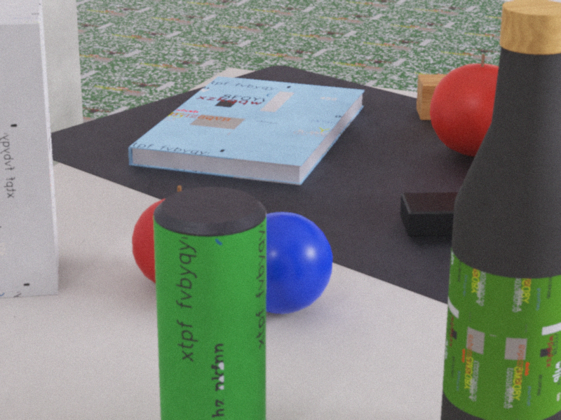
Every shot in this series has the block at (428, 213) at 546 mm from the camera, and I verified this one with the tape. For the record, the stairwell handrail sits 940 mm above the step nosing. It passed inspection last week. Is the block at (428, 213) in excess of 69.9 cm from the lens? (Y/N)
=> N
